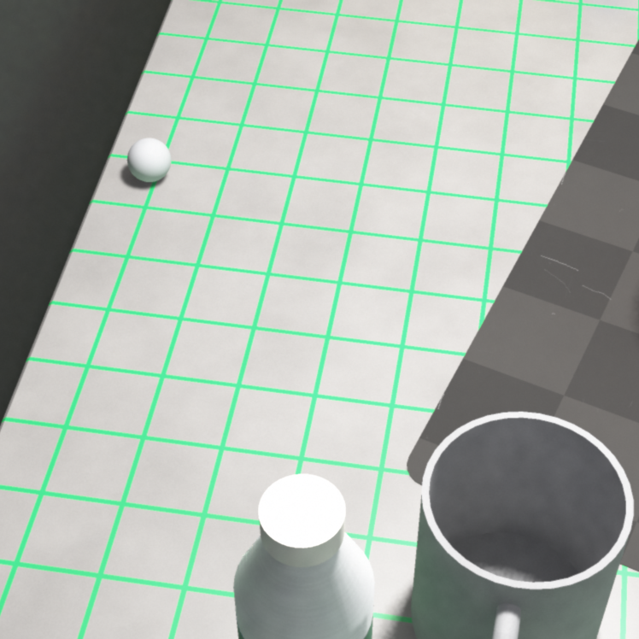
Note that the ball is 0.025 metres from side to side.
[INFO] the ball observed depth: 0.8 metres
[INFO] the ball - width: 0.025 metres
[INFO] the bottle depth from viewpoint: 0.482 metres
